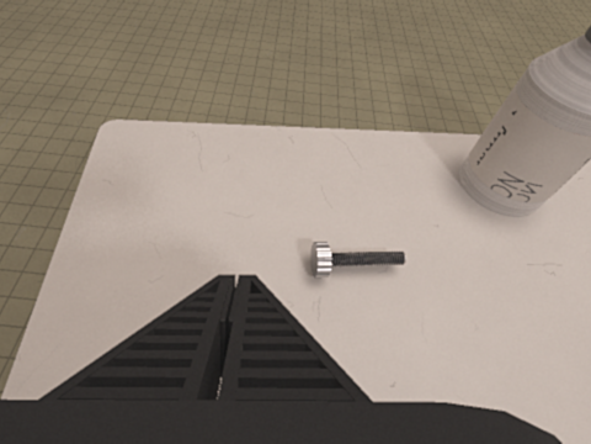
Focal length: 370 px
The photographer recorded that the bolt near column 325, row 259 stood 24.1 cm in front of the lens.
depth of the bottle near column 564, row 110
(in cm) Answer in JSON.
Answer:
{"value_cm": 24.1}
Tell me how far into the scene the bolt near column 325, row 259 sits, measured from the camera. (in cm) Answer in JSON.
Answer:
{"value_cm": 24.1}
